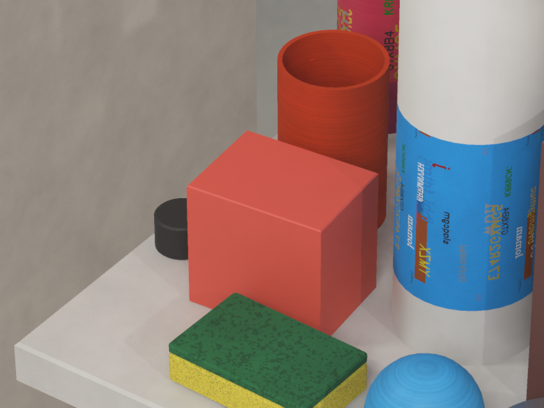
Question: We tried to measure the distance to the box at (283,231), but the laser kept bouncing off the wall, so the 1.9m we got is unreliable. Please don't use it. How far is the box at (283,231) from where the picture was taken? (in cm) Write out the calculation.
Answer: Real size ≈ 11.7 cm
Edges: (187, 209), (376, 253)
Apparent size = √((376 − 187)² + (253 − 209)²) = 194 px
Focal length ≈ 2840 px
Depth = focal length × real size / apparent size = 2840 × 11.7 / 194 = 171.3 cm
